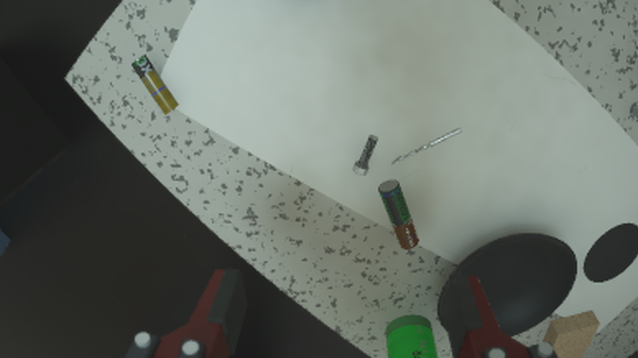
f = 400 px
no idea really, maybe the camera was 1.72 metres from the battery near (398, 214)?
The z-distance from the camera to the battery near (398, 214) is 0.33 metres.
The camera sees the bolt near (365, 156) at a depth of 0.31 metres.
